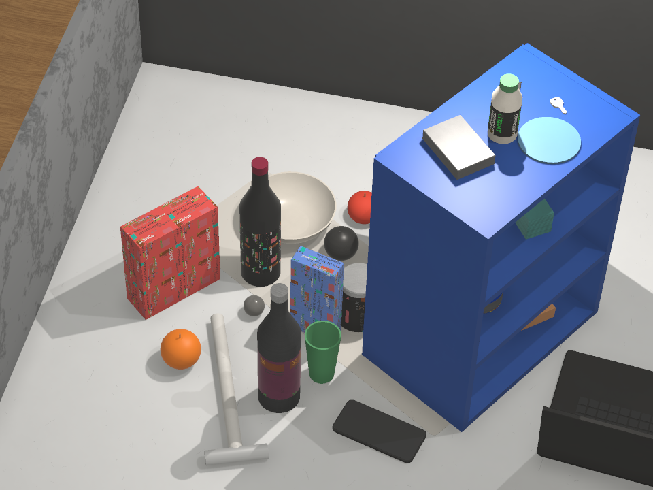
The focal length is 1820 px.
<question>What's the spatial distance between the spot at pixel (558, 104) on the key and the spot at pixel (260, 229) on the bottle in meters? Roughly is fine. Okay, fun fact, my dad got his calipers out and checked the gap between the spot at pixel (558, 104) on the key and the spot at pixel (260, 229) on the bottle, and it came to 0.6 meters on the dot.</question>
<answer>0.6 meters</answer>
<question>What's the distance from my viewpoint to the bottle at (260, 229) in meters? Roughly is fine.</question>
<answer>about 3.2 meters</answer>
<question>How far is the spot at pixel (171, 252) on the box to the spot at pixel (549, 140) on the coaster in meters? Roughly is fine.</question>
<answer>about 0.7 meters</answer>
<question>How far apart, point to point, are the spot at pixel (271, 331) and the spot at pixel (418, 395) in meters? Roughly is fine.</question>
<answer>about 0.3 meters</answer>
